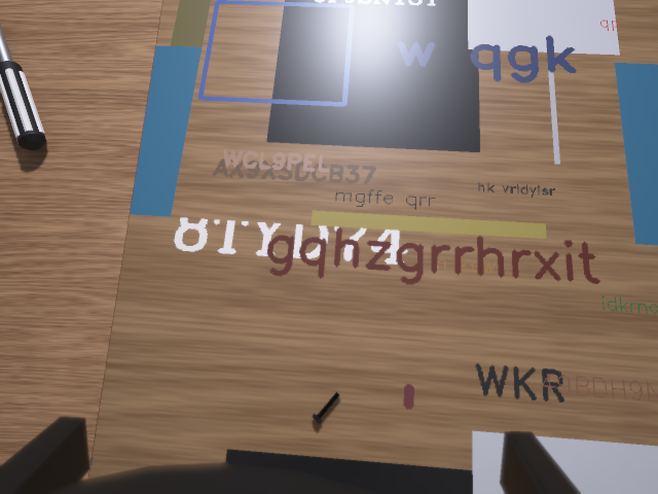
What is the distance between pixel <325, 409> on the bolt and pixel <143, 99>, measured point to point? about 21.3 cm
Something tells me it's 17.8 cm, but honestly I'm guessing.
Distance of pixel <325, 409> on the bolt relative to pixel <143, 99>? about 21.3 cm
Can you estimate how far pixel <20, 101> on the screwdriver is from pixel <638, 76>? about 36.8 cm
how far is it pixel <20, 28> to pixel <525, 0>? about 33 cm
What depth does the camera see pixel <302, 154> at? about 28.6 cm
